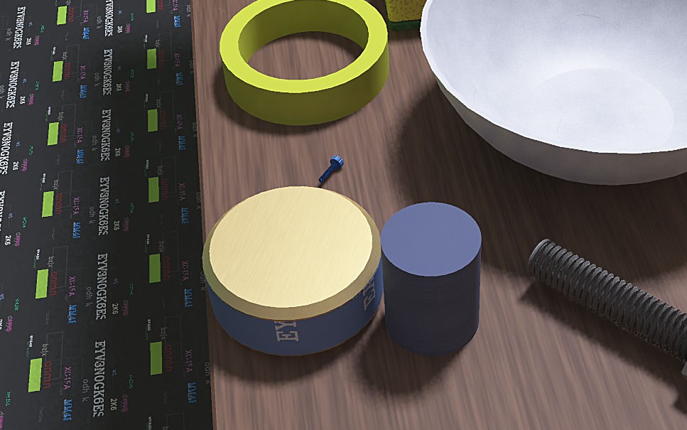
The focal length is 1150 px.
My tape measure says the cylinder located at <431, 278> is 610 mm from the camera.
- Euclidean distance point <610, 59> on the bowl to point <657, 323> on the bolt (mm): 255
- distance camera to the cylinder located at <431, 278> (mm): 610
